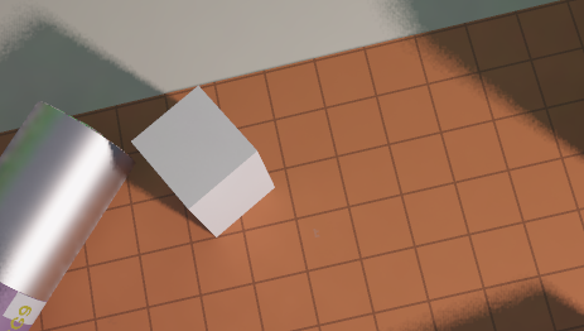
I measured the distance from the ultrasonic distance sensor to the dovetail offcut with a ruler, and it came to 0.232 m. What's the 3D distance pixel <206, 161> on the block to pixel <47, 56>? Roughly 0.088 m
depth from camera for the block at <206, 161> Roughly 0.201 m
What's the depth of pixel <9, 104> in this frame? Roughly 0.253 m
